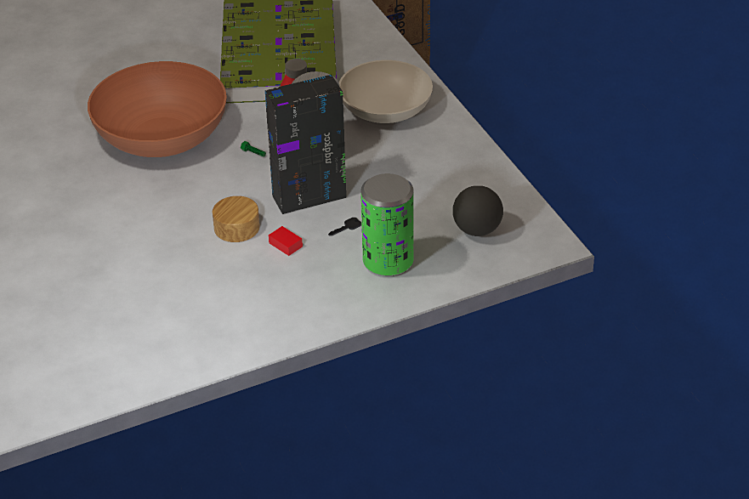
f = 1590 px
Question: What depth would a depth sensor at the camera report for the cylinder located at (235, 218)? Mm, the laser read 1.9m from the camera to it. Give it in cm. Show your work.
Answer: Depth: about 190.0 cm, as given
So the depth is 190.0 cm.
